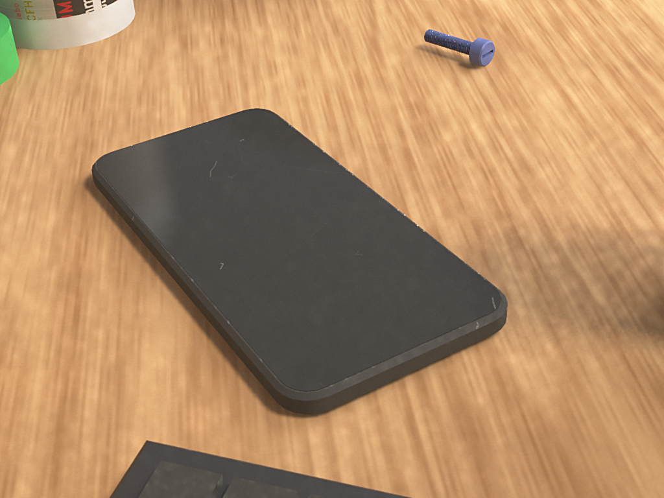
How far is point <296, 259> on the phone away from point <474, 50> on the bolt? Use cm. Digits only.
16.6
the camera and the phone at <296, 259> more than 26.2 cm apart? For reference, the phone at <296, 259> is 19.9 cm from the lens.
No
